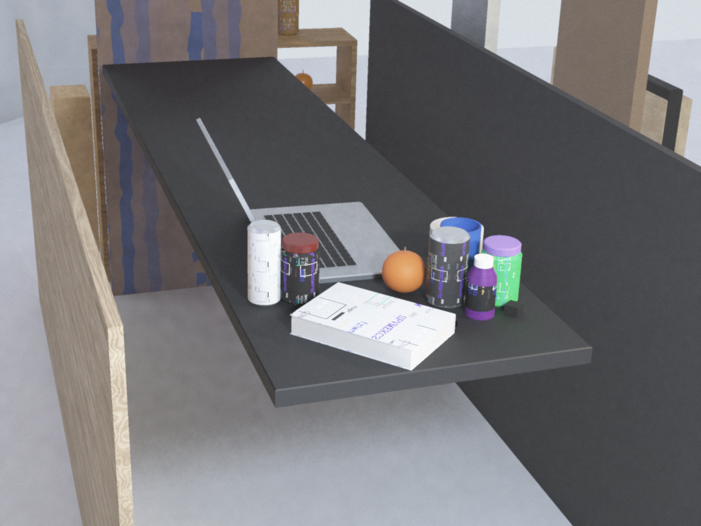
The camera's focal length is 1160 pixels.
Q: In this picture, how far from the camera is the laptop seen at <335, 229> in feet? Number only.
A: 7.1
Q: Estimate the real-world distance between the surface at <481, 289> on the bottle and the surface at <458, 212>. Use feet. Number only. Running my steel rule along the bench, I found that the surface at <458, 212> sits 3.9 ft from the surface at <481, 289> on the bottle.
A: 3.9
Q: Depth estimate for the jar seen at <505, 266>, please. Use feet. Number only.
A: 6.1
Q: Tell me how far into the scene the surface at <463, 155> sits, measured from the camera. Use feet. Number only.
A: 9.6
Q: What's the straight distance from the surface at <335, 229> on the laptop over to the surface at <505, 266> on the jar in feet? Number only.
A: 1.3
